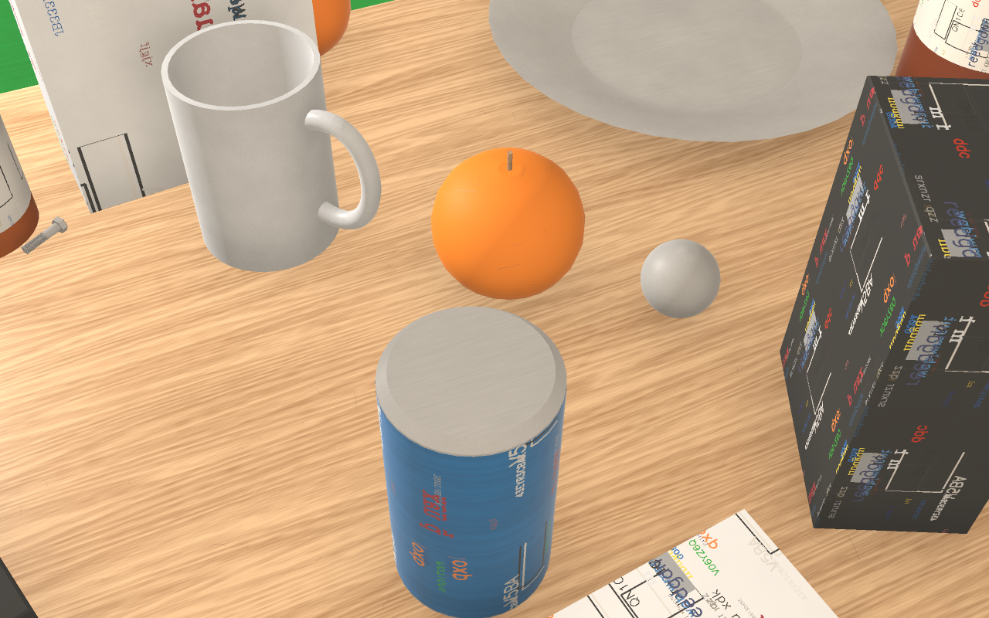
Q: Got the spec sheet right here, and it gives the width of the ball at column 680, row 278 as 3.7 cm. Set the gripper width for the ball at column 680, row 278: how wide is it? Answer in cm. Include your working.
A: Physical size ≈ 3.7 cm, as given
No estimate is needed, so the answer is 3.7 cm.
